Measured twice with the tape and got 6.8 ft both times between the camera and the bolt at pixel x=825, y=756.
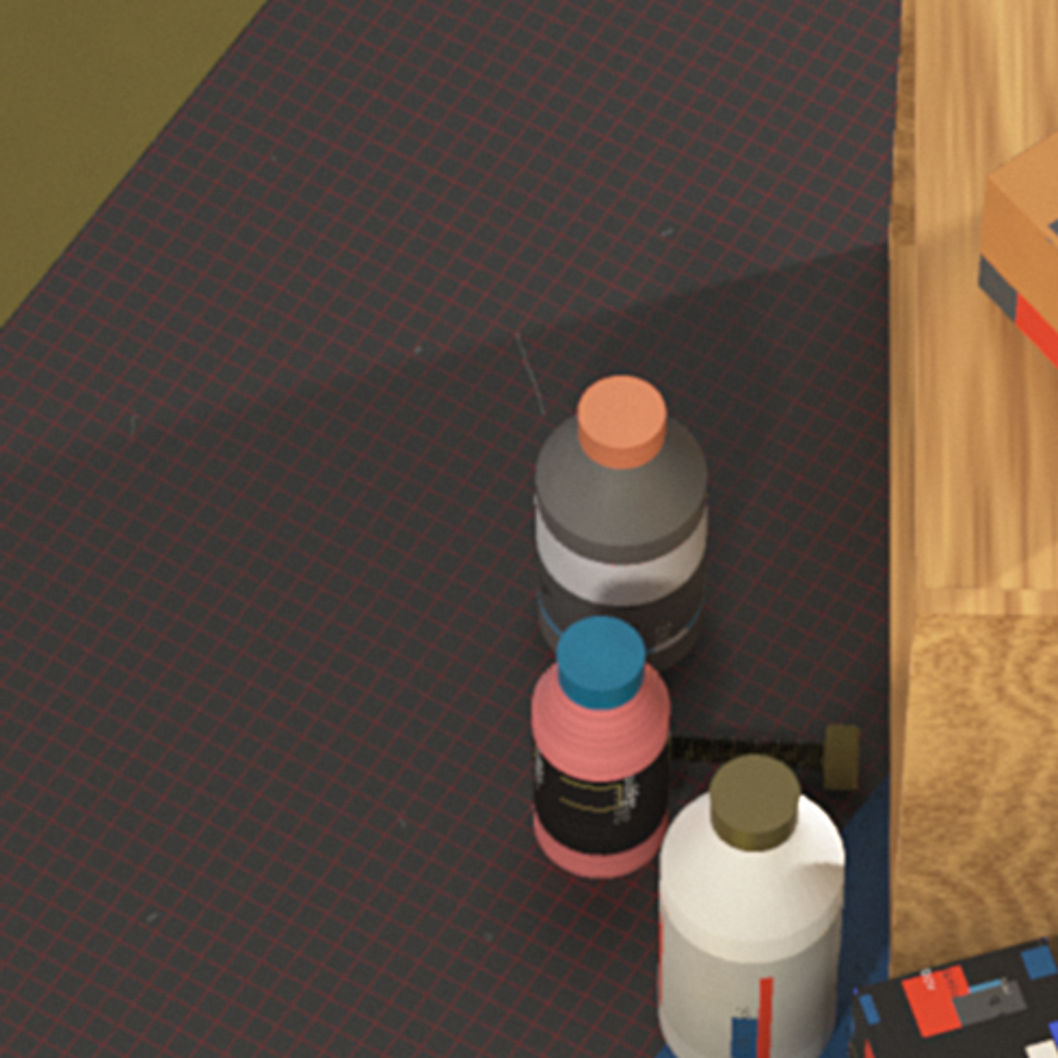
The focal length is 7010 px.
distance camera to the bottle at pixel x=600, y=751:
6.6 ft
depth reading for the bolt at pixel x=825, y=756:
6.8 ft
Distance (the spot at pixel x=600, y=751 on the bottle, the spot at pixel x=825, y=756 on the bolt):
0.3 ft
